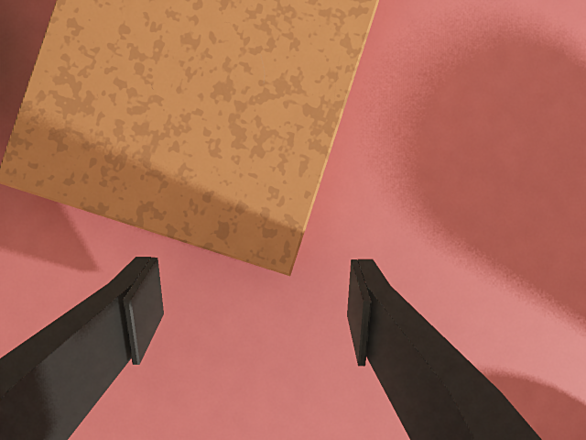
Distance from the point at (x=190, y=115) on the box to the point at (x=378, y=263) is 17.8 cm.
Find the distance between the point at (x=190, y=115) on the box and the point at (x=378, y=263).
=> I get 17.8 cm.
